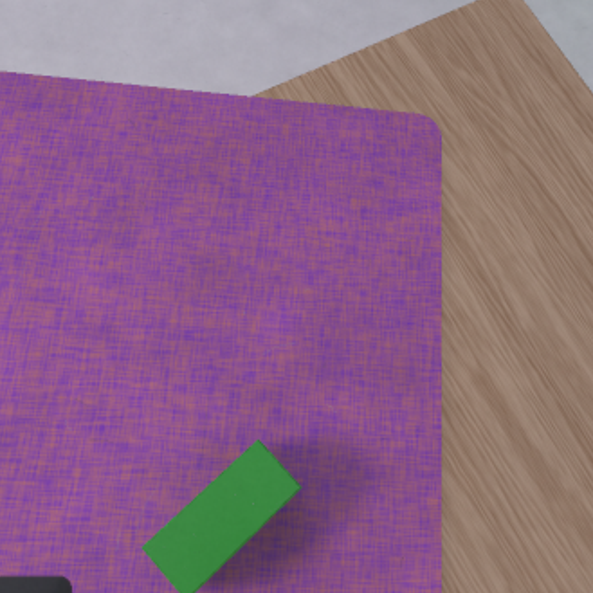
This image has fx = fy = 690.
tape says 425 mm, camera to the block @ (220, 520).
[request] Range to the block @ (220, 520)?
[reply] According to the information above, 425 mm.
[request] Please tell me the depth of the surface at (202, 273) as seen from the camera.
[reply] The camera is 533 mm from the surface at (202, 273).
